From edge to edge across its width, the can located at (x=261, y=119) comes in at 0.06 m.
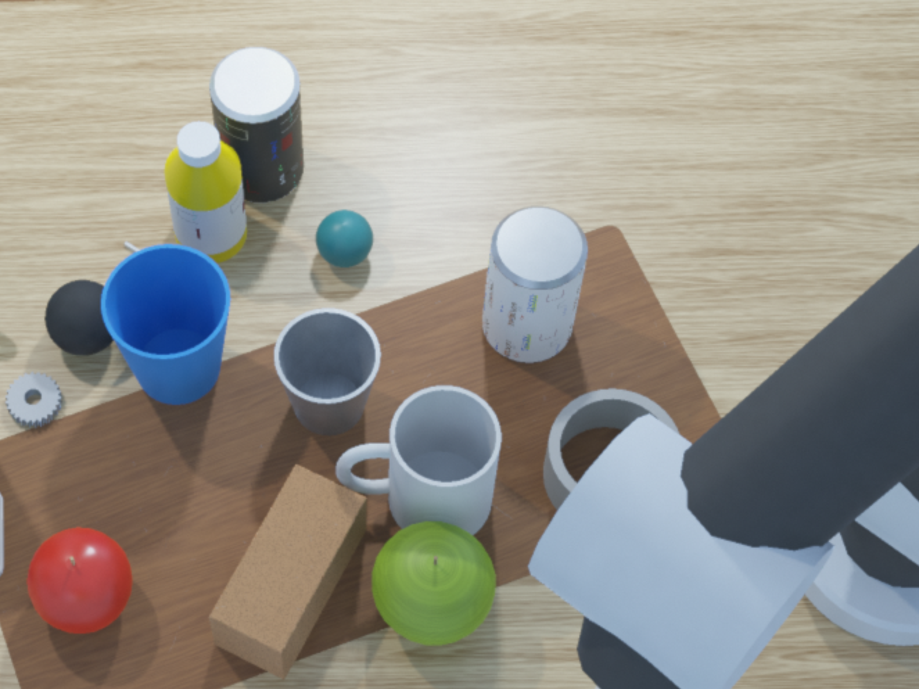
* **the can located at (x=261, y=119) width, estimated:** 0.06 m
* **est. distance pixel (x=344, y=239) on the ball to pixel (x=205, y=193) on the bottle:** 0.11 m
